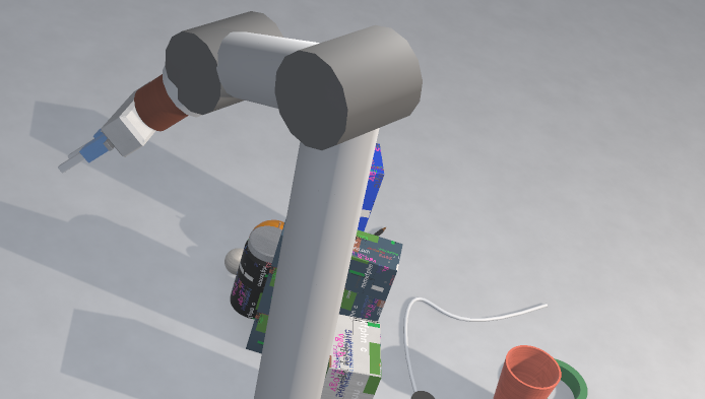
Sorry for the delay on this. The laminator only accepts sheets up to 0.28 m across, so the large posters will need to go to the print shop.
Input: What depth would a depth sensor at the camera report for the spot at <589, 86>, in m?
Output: 2.67 m
